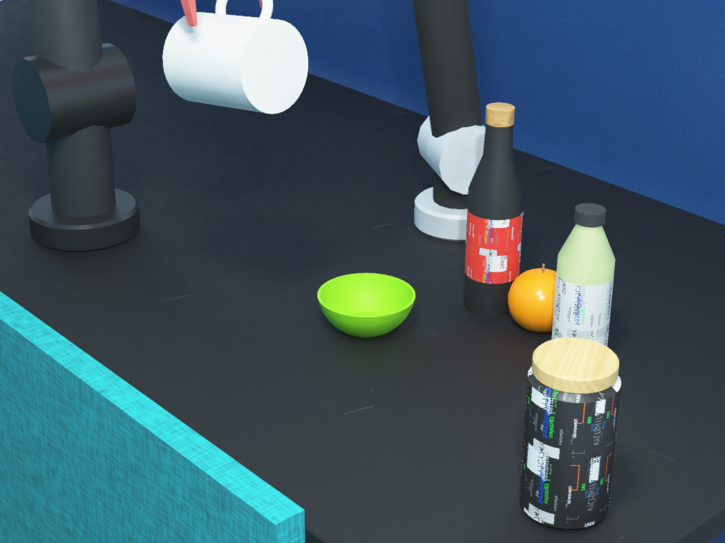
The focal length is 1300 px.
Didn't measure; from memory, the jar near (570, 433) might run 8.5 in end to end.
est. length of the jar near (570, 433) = 6.2 in
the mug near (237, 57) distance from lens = 46.1 in
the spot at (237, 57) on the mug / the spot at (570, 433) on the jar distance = 17.7 in
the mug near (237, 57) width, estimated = 5.1 in
